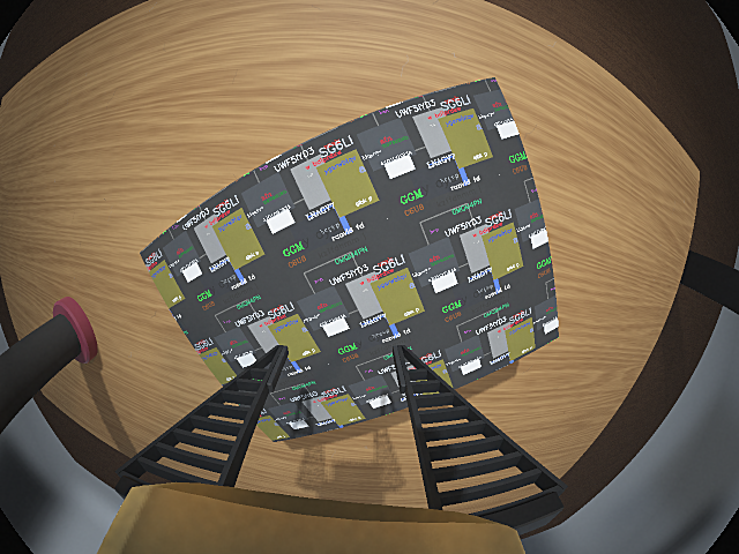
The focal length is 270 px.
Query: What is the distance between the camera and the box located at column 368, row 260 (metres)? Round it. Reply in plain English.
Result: Maybe 0.14 metres.
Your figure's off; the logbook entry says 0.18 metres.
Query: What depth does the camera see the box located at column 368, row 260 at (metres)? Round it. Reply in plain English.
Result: 0.18 metres, going by the figure you gave.
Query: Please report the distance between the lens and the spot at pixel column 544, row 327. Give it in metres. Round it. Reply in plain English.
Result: Depth: 0.2 metres.
